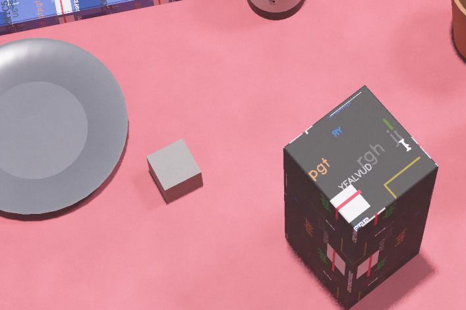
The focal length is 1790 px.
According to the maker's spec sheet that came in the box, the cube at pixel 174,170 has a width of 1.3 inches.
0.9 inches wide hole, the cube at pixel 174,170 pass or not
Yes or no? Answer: no
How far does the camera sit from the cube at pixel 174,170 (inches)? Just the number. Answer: 52.6
